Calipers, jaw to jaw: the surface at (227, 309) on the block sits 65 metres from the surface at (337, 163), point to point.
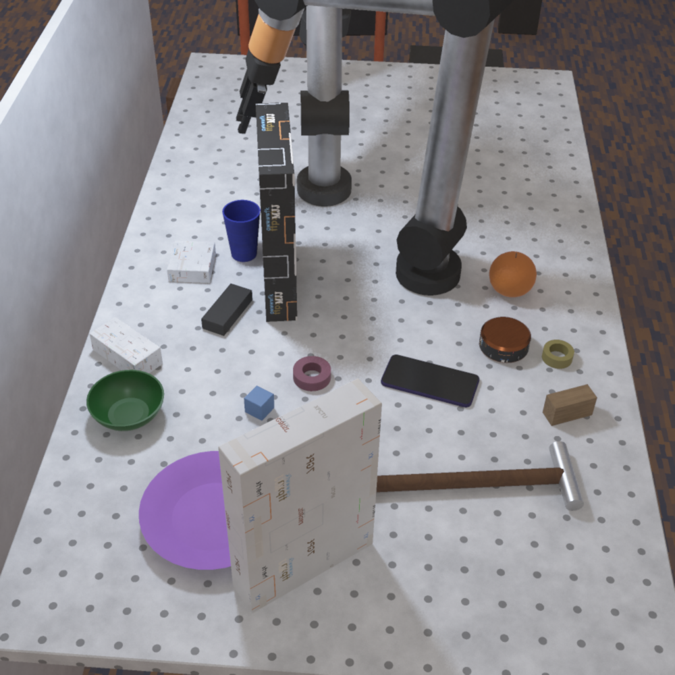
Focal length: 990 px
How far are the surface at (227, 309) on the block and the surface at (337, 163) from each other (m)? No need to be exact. I think there's been a mix-up: it looks like 0.4 metres, not 65 metres.
